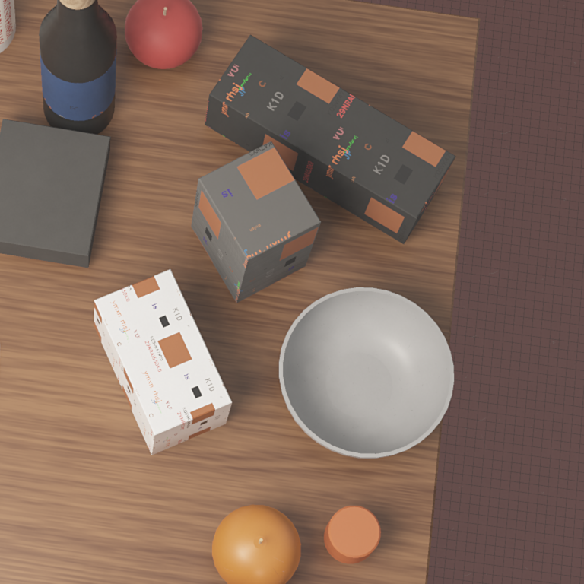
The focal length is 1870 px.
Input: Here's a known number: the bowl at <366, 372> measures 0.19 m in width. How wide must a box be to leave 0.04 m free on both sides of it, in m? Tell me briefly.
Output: That comes to 0.27 m.
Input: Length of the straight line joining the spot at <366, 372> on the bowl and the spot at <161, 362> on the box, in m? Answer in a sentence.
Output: The spot at <366, 372> on the bowl and the spot at <161, 362> on the box are 0.25 m apart.
